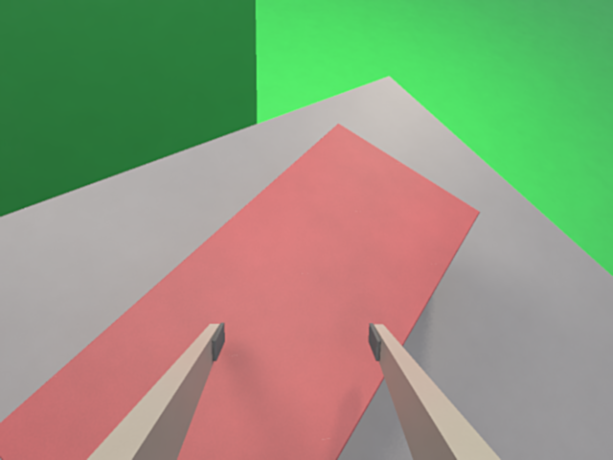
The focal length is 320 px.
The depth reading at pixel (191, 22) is 52.8 cm.
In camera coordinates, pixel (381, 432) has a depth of 19.5 cm.
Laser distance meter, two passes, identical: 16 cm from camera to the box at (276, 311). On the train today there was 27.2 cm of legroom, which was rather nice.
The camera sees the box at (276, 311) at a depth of 16 cm.
